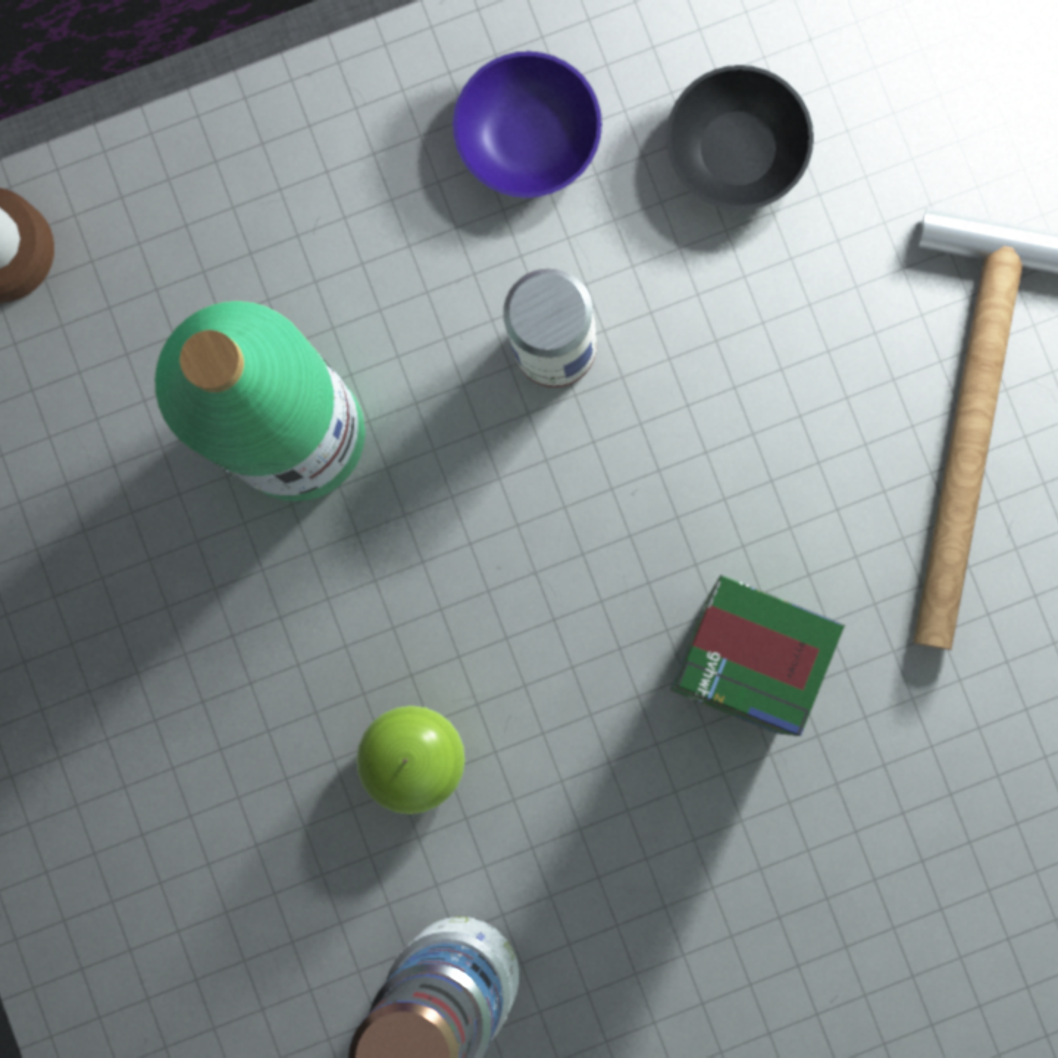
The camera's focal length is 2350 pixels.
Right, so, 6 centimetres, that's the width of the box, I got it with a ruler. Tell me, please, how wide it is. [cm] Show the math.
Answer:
Physical span = 6.0 cm, as given
No estimate is needed, so the answer is 6.0 cm.
